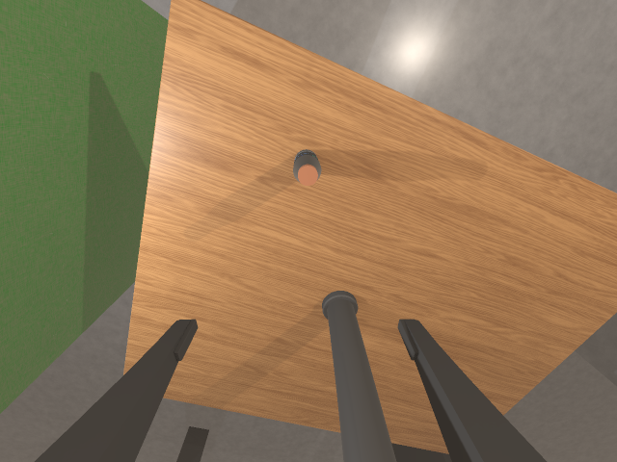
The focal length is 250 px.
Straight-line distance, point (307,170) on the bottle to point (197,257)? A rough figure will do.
14 in.

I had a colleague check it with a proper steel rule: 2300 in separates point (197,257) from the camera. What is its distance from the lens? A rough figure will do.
About 23 in, going by the photo. Is 2300 in a typo?

